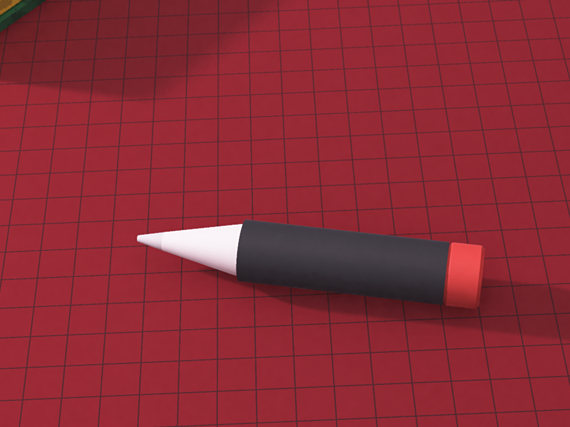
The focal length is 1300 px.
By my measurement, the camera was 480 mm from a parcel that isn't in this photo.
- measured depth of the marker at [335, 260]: 378 mm
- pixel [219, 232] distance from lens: 387 mm
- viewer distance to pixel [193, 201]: 417 mm
